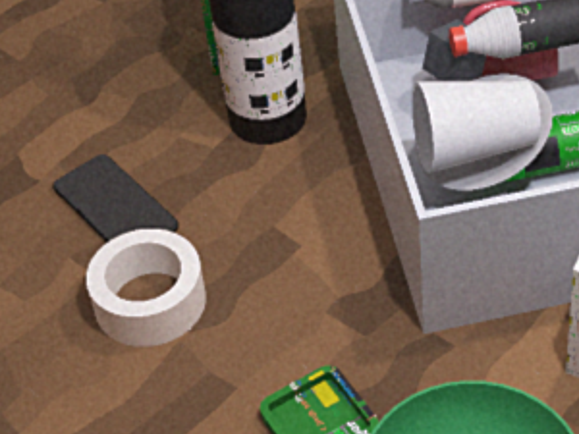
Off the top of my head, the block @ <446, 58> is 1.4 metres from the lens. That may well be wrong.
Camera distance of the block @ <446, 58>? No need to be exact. about 1.6 metres
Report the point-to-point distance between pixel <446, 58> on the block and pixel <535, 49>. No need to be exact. about 0.1 metres
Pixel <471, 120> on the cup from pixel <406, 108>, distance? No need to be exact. about 0.2 metres
